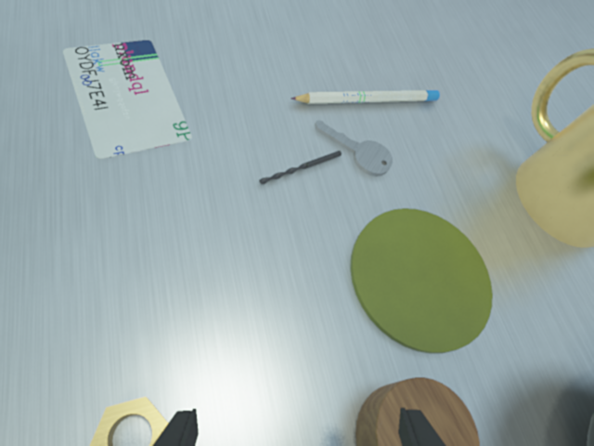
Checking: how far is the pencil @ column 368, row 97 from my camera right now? 28.6 cm
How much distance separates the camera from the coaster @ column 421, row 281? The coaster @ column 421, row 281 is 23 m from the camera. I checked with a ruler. I think there's been a mix-up: it looks like 23 cm, not 23 m.
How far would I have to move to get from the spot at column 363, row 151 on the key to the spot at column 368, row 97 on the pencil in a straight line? 4.7 cm
